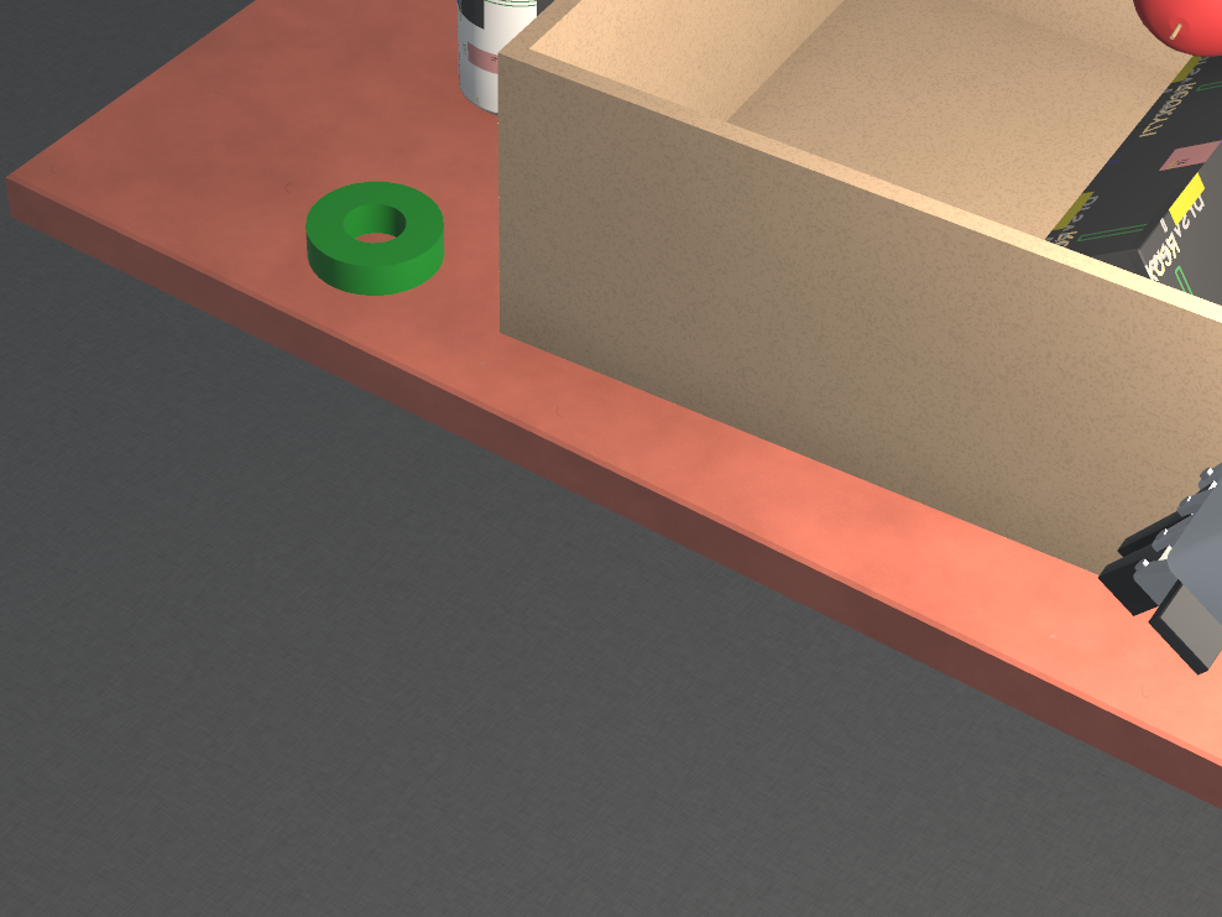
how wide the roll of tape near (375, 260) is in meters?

Width-wise, the roll of tape near (375, 260) comes in at 0.07 m.

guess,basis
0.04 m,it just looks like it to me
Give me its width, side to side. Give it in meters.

For the roll of tape near (375, 260), the width is 0.07 m.

